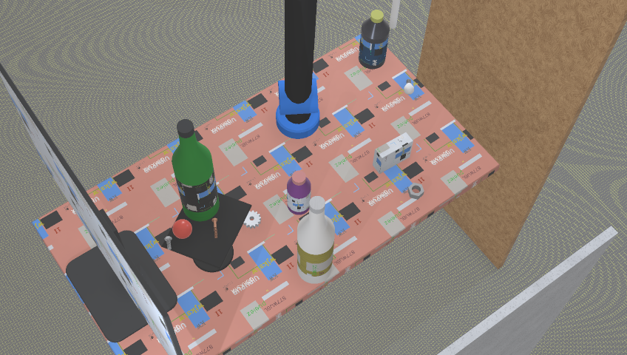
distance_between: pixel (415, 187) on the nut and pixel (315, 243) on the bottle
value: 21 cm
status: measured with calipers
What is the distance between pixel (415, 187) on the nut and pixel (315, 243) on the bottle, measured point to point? 21 cm
